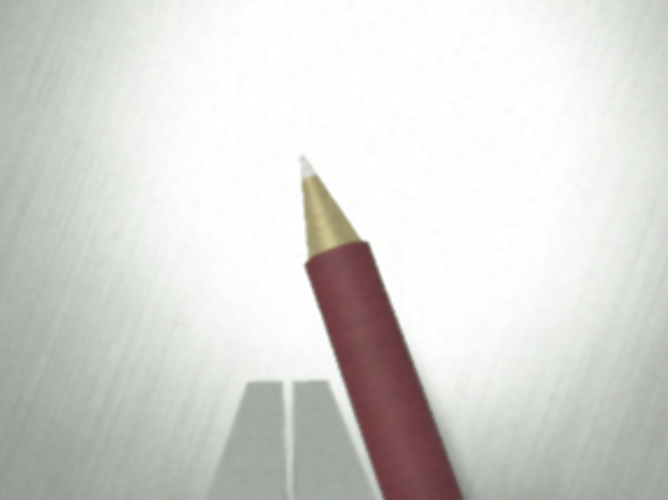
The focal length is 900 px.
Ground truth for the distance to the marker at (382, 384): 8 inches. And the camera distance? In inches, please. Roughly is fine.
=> 8 inches from the camera.
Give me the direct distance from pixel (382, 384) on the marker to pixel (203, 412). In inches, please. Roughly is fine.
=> 2 inches
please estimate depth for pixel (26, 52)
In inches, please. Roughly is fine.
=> That's 10 inches.
